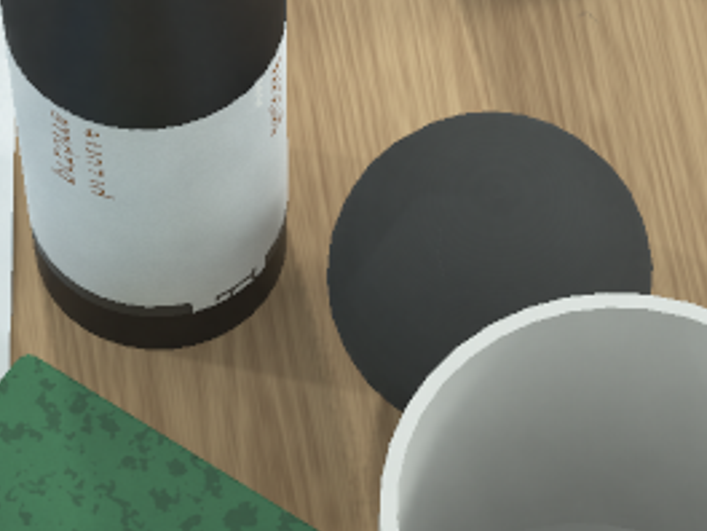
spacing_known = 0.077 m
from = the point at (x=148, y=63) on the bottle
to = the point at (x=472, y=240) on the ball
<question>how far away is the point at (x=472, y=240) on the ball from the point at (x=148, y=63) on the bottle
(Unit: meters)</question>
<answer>0.077</answer>
